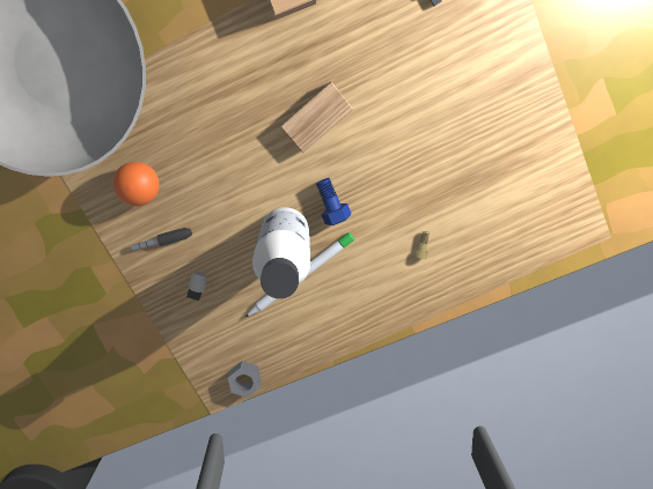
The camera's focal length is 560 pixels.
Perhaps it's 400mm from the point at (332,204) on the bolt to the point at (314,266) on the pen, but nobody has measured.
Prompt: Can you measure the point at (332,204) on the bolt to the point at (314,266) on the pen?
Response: About 71mm apart.

